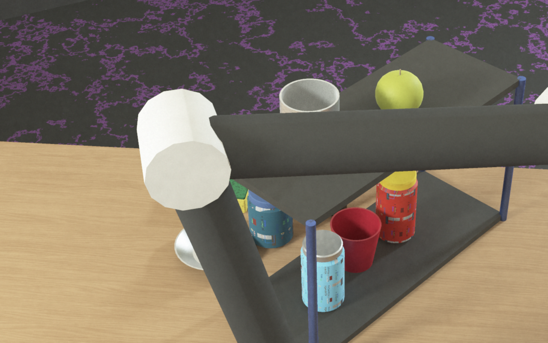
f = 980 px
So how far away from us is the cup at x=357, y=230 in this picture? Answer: 5.8 feet
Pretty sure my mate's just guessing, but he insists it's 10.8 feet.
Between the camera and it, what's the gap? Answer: 5.8 feet
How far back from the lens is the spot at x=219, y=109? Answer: 11.7 feet
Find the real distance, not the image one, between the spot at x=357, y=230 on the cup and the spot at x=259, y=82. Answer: 6.5 feet
